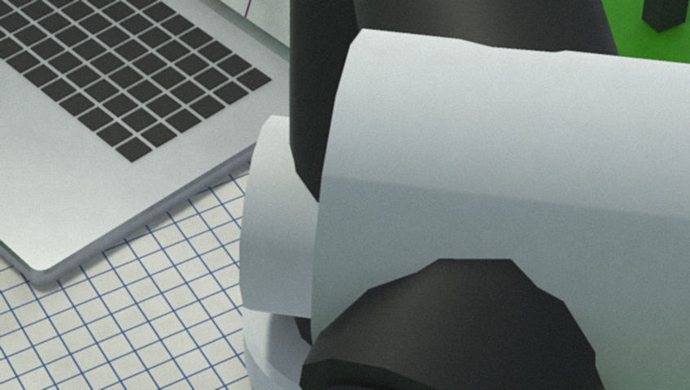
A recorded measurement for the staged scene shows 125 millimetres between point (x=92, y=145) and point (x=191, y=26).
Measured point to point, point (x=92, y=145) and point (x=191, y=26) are 125 millimetres apart.
